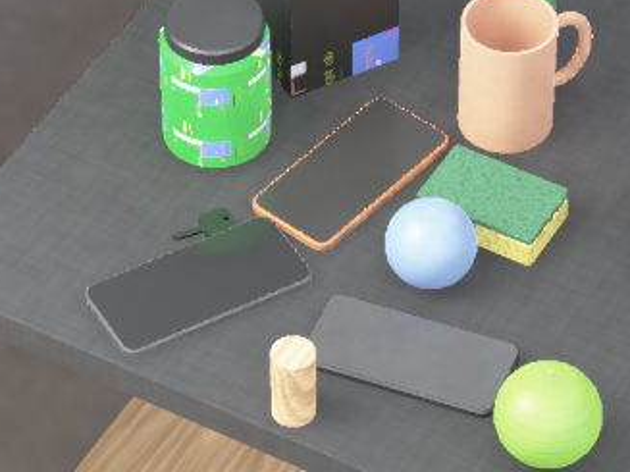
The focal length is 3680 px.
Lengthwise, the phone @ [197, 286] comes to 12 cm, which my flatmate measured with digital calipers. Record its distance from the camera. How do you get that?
Physical size = 12.0 cm (given)
Edges: (102, 326), (294, 247)
Size in pixels = √((294 - 102)² + (326 - 247)²) = 208 px
Distance = focal length × physical size / size in pixels = 3680 × 12.0 / 208 = 212.3 cm
